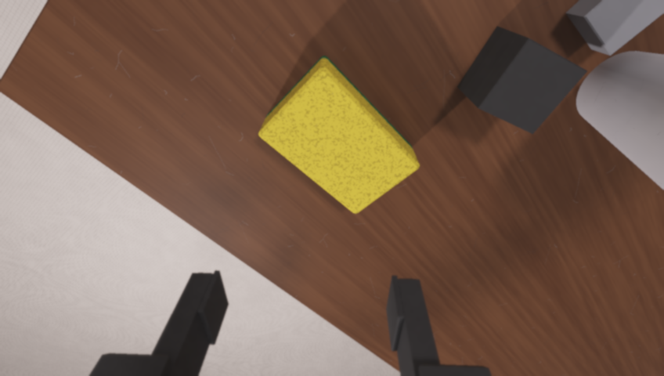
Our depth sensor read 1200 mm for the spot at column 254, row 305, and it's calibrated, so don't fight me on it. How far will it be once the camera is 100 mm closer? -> That would be 1100 mm.
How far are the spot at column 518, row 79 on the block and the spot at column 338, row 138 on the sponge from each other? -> 97 mm
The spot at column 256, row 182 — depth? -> It's 241 mm away.
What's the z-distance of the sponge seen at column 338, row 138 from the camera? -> That's 188 mm.
